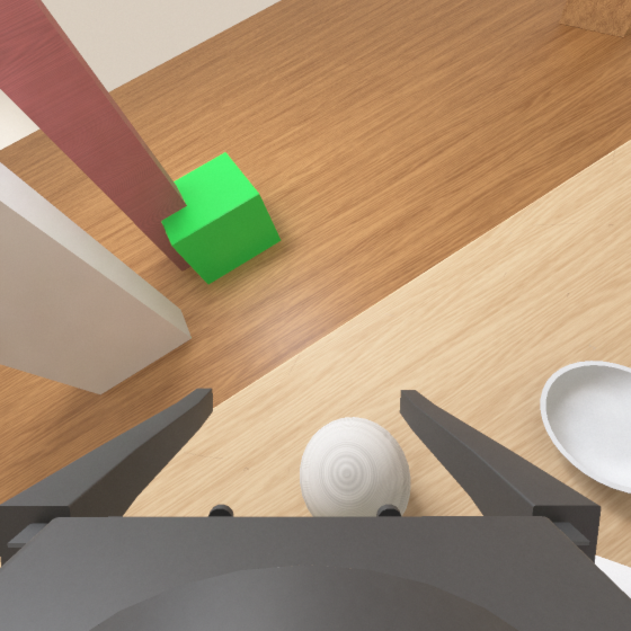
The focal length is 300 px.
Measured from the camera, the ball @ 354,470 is 16cm away.
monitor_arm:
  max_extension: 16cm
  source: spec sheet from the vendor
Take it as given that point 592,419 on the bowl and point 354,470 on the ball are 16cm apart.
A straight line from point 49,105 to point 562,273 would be 135cm long.
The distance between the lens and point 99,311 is 103cm.
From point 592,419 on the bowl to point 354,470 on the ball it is 16cm.
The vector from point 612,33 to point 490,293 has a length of 264cm.
